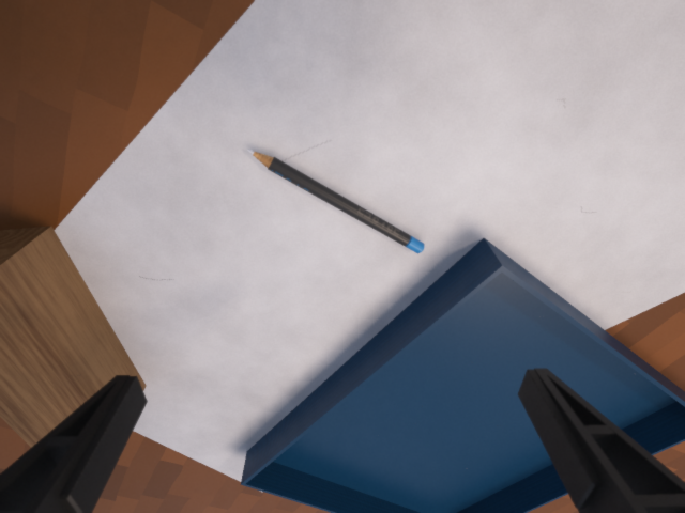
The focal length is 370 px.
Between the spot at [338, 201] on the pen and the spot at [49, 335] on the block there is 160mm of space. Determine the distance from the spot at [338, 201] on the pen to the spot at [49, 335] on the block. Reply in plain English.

Straight line: 160mm.

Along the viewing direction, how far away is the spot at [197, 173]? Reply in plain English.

179mm.

